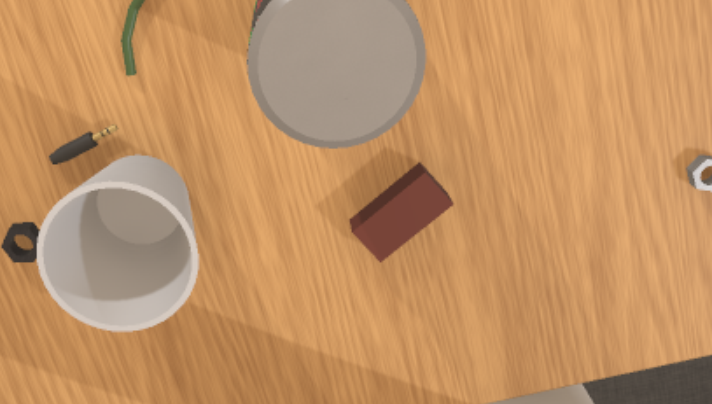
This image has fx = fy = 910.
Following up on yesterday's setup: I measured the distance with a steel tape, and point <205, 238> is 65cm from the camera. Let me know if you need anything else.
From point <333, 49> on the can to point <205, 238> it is 24.4cm.
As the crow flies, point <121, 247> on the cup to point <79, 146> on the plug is 7.8cm.
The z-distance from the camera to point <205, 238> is 65cm.
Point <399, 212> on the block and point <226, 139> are 12.9cm apart.
